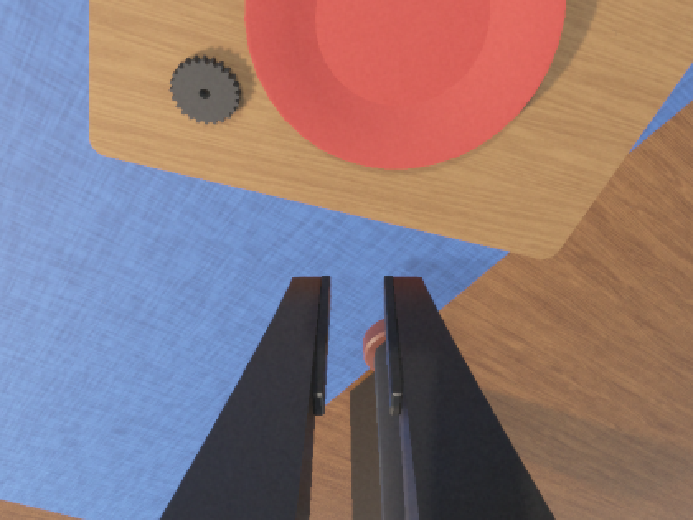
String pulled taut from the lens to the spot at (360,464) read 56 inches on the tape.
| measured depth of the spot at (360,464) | 56 inches. |
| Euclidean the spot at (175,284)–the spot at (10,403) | 9 inches. |
